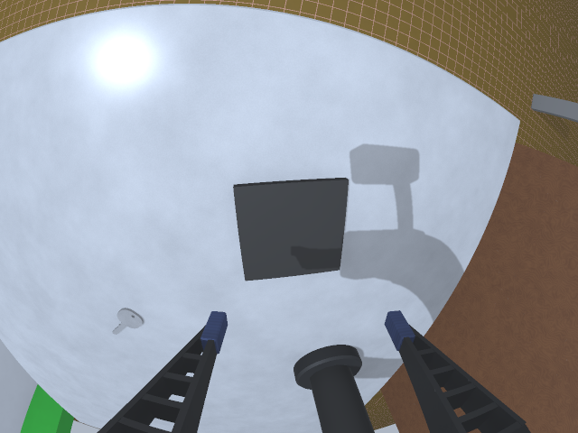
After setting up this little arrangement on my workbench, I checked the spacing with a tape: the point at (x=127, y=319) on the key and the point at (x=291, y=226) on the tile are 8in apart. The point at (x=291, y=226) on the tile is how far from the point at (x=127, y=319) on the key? The stated value is 8in.
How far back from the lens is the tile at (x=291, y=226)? Depth: 8in.
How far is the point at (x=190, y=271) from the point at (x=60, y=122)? I get 7in.
